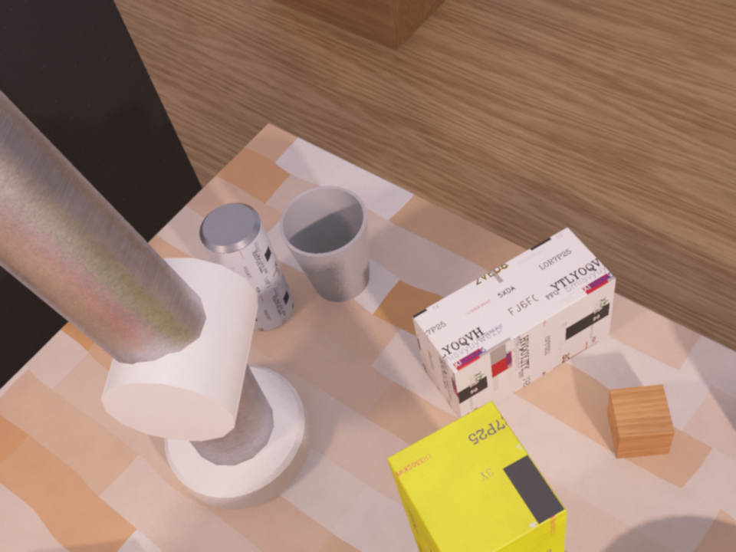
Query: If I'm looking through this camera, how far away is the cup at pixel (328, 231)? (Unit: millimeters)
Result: Approximately 862 mm.
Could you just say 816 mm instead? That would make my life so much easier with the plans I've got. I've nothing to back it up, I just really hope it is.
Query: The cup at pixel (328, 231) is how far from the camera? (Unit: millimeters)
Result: Approximately 862 mm.
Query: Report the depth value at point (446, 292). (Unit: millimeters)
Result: Approximately 848 mm.
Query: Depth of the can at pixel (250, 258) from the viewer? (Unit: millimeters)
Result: Approximately 762 mm.
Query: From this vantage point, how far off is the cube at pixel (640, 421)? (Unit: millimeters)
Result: Approximately 703 mm.
